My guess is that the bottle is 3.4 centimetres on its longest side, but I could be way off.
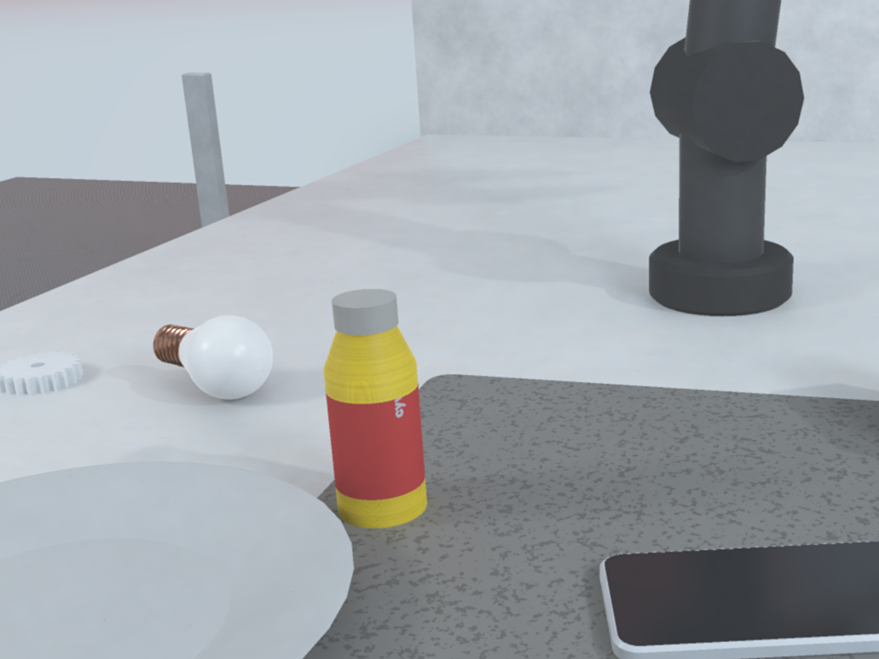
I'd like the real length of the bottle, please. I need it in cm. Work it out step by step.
Distance from the camera ≈ 53.9 cm
Endpoints: (363, 289), (384, 526)
Size in the image = √((384 − 363)² + (526 − 289)²) = 238 px
Focal length ≈ 1140 px
Real size = distance from the camera × size in the image ÷ focal length = 53.9 × 238 ÷ 1140 = 11.3 cm
